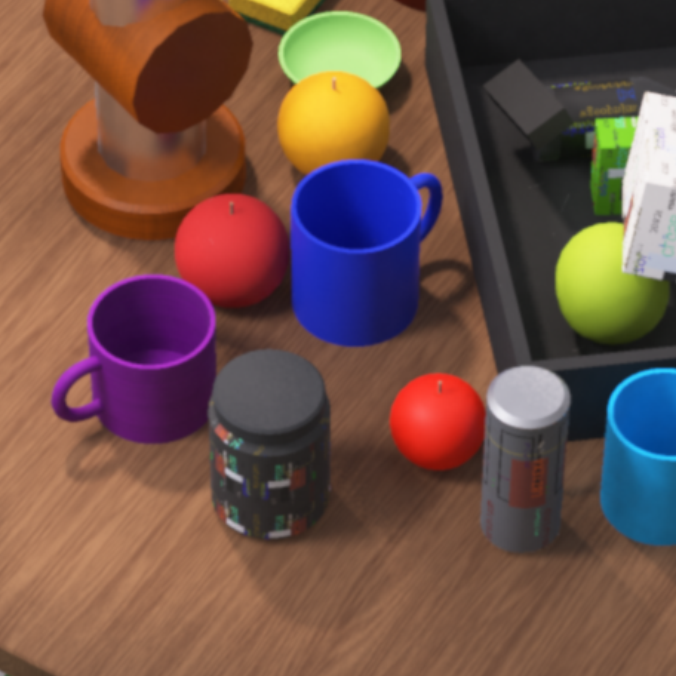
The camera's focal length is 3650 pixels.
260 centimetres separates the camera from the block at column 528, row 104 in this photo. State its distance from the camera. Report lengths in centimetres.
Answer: 260 centimetres
